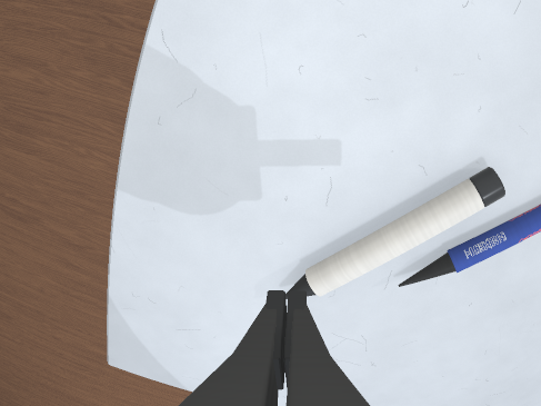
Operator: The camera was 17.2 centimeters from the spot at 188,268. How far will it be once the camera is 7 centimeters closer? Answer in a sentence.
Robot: That comes to 10.2 centimeters.
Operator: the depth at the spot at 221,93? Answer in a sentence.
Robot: The depth of the spot at 221,93 is 13.3 centimeters.
